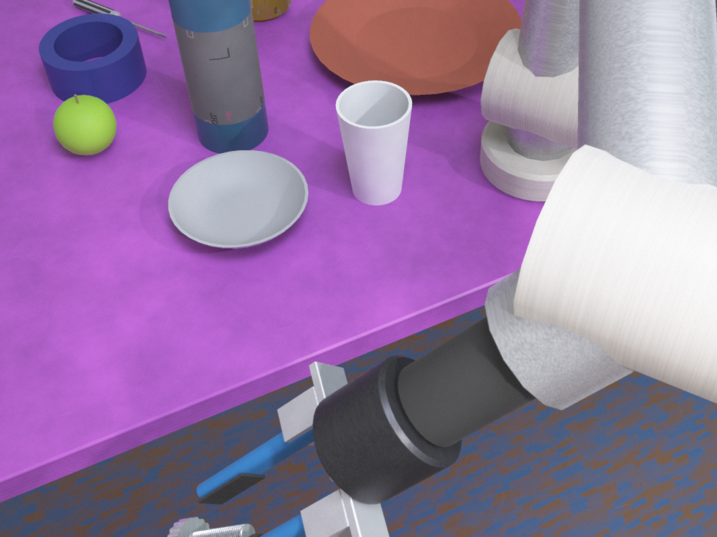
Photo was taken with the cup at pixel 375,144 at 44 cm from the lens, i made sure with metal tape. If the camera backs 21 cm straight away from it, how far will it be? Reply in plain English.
That comes to 65 cm.
